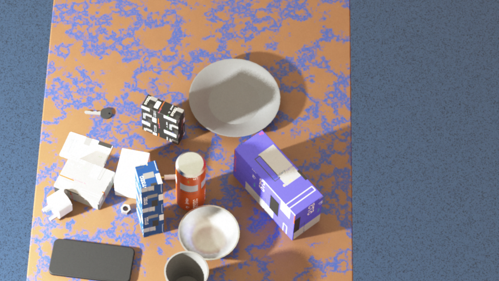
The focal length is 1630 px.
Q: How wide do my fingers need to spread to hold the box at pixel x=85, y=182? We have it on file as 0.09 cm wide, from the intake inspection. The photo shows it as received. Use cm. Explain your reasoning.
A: 0.09 cm can't be right, so I'll go by the picture.
Depth ≈ 295.0 cm
Edges: (61, 172), (108, 191)
Span in the image = √((108 - 61)² + (191 - 172)²) = 51 px
Real span = depth × span in the image / focal length = 295.0 × 51 / 1630 = 9.2 cm
